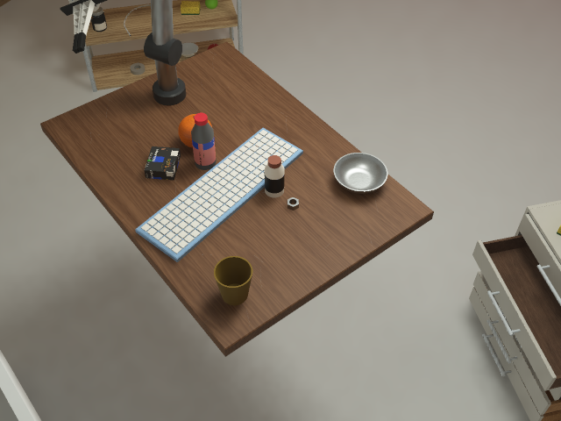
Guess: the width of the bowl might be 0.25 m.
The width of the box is 0.08 m.
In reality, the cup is 0.07 m wide.
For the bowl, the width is 0.13 m.
